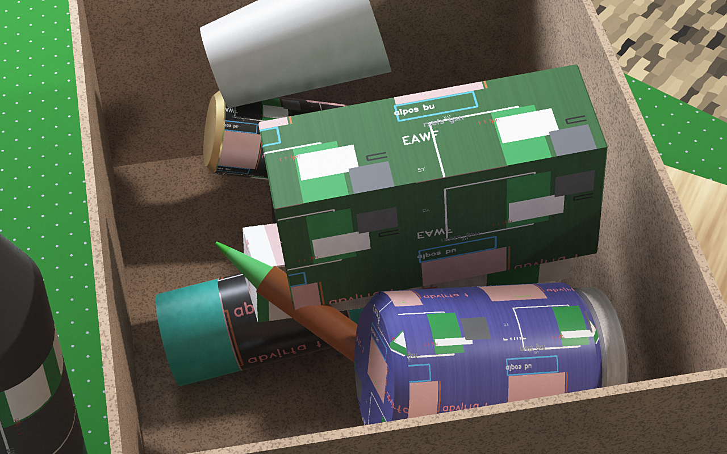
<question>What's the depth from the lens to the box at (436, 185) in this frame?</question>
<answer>about 75.4 centimeters</answer>
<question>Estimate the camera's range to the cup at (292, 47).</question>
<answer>about 86.8 centimeters</answer>
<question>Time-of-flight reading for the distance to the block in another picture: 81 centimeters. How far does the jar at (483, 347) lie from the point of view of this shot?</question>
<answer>about 73.7 centimeters</answer>
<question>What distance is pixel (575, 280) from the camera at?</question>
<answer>about 97.1 centimeters</answer>
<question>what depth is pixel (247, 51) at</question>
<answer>about 87 centimeters</answer>
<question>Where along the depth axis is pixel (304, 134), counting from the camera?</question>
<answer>about 77.2 centimeters</answer>
